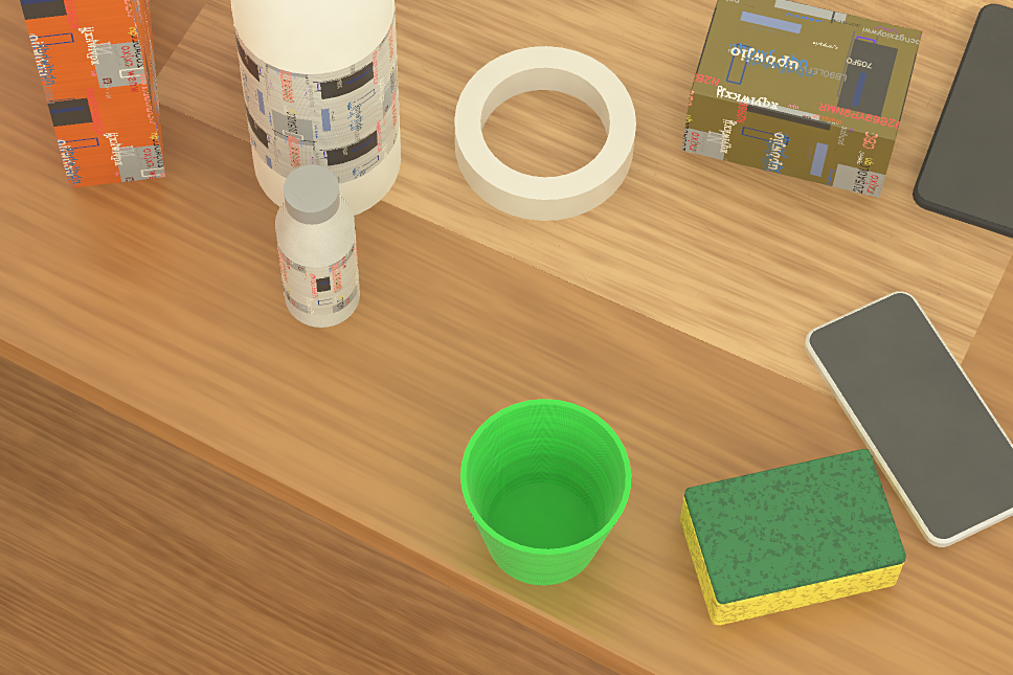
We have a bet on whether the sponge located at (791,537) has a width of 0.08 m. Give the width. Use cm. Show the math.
Distance ~ 136.2 cm
Opposite edges: (777, 468), (808, 604)
Size in the image = sqrt((808 - 777)**2 + (604 - 468)**2) = 139 px
Focal length ~ 2540 px
Actual size = distance * size in the image / focal length = 136.2 * 139 / 2540 = 7.5 cm
